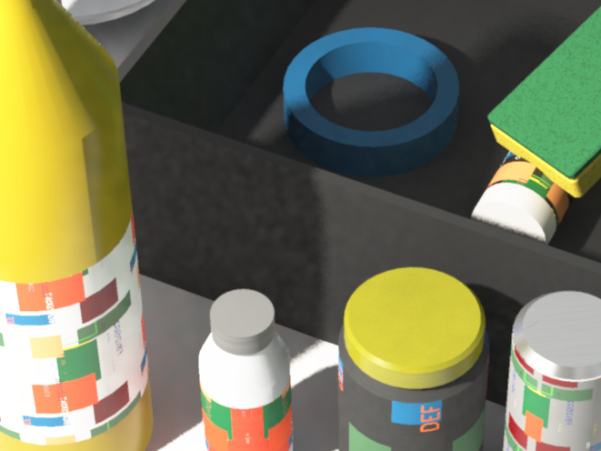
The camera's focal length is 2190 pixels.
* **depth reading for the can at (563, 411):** 97.9 cm
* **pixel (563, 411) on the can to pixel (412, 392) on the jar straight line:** 7 cm
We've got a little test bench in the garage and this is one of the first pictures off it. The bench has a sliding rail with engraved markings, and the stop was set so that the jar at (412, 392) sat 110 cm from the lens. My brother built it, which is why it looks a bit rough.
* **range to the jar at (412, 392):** 110 cm
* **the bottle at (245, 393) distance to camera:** 113.3 cm
